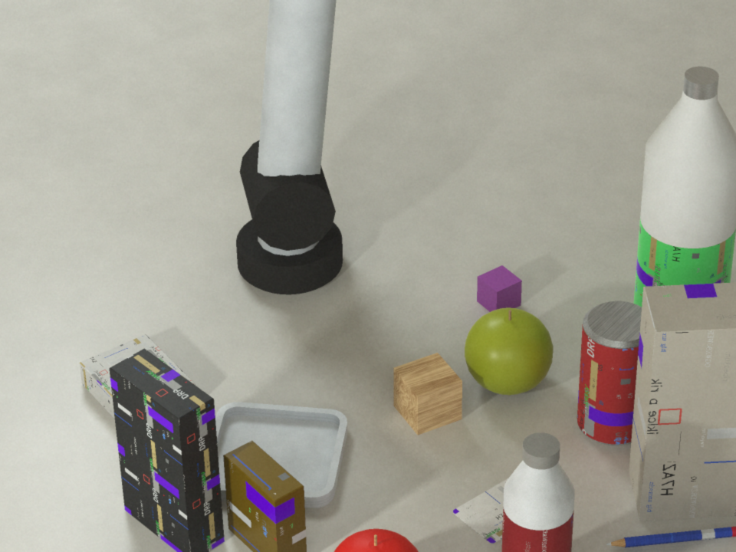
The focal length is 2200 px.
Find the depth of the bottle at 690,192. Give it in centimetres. Approx. 195 centimetres.
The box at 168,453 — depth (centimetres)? Approx. 183 centimetres.
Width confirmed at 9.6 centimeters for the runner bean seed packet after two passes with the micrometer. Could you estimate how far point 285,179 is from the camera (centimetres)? Approx. 212 centimetres.
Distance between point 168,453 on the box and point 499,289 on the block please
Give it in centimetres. Approx. 45 centimetres.
